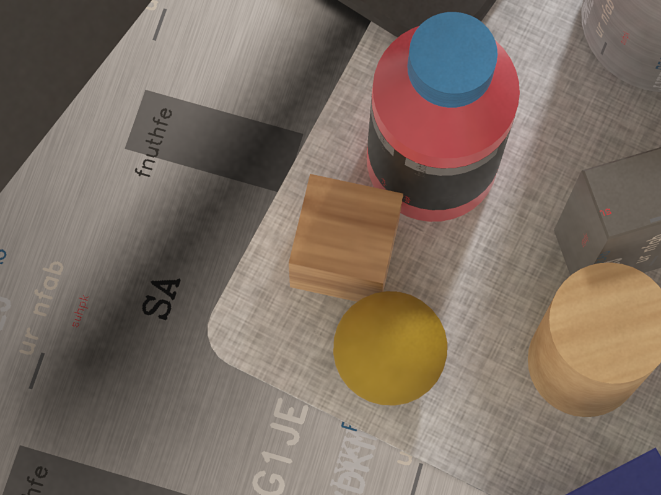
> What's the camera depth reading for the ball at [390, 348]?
595 mm
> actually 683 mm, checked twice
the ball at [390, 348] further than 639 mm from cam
Yes
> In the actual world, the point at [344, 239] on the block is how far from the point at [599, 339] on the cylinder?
119 mm
